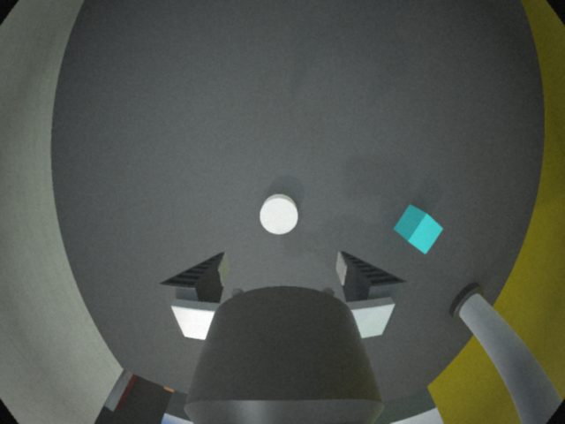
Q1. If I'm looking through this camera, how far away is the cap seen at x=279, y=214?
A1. 22.2 cm

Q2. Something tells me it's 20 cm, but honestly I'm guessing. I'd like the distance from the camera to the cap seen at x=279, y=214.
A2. 22.2 cm

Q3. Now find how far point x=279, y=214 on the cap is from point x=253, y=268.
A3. 9.1 cm

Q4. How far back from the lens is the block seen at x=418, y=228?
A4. 20.6 cm

